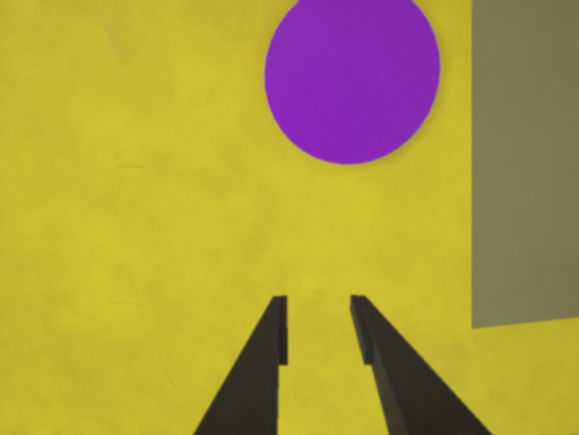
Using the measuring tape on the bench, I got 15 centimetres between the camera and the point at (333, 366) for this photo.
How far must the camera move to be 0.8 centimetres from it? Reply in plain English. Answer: Going by the figure you gave, it's 14.2 centimetres.
